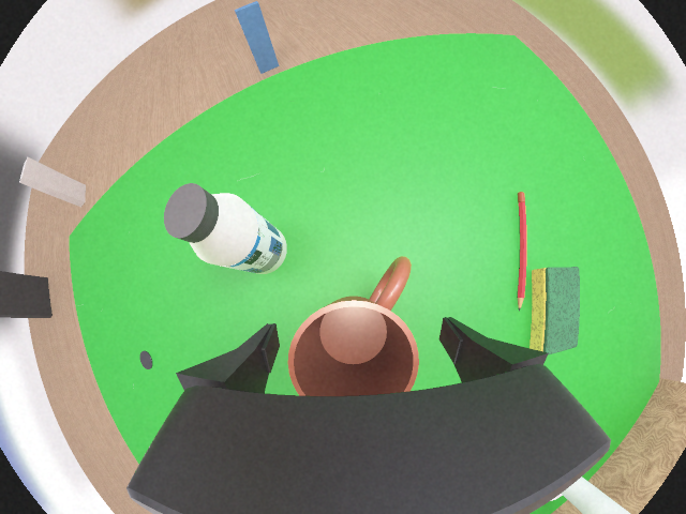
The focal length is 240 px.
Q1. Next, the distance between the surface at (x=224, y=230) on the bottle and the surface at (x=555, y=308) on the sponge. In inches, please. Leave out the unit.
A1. 11.6

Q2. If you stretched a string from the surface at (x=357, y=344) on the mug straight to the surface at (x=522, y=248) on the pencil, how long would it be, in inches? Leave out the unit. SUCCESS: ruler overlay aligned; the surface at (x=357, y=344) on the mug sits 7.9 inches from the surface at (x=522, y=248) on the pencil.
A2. 7.9

